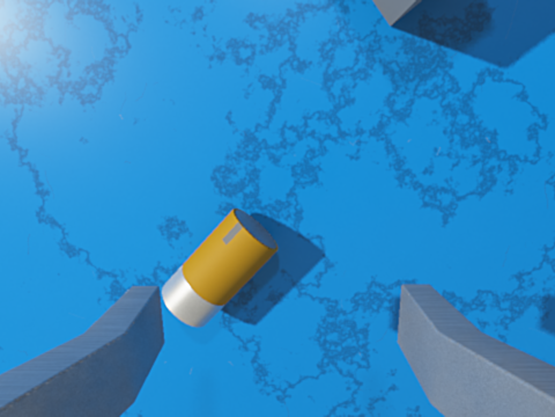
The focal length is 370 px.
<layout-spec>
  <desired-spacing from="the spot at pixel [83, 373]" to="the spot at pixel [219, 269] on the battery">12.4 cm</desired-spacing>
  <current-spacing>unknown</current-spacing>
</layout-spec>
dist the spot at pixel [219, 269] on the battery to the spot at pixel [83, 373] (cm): 10.8
